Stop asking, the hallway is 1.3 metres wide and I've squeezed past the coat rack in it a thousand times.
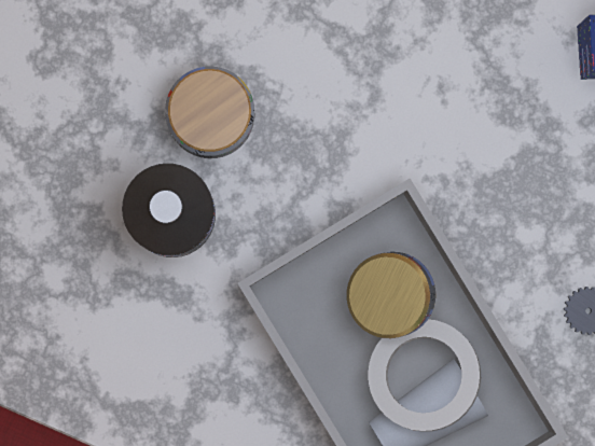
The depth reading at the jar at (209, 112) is 4.2 metres.
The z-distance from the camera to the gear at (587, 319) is 4.3 metres.
